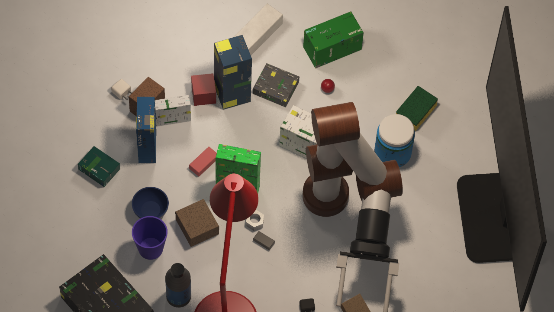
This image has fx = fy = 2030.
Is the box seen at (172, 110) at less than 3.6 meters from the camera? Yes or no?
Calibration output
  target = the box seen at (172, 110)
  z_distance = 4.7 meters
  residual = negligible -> no
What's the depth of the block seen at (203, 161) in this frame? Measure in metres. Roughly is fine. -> 4.7 meters
